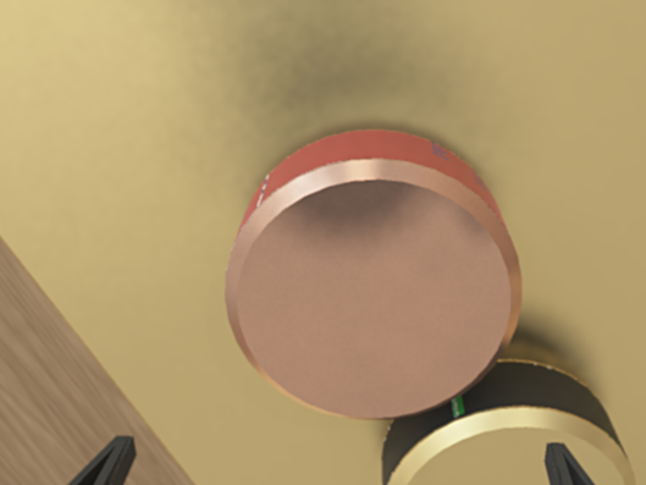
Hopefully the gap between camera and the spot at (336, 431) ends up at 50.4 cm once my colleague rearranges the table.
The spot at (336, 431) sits 28 cm from the camera.
